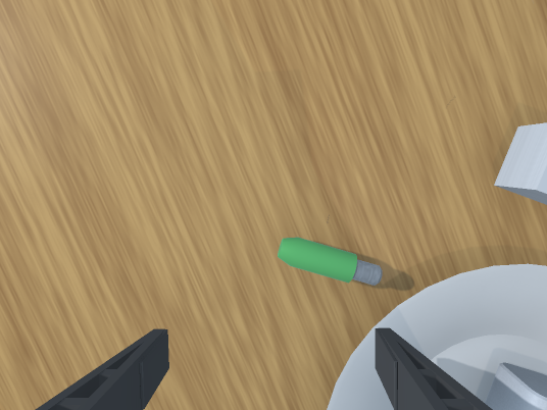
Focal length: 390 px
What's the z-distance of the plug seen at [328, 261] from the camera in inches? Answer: 7.1 inches.
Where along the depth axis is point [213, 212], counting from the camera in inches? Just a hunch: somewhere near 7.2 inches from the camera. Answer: 7.5 inches.
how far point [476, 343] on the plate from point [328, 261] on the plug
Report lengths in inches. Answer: 3.5 inches.
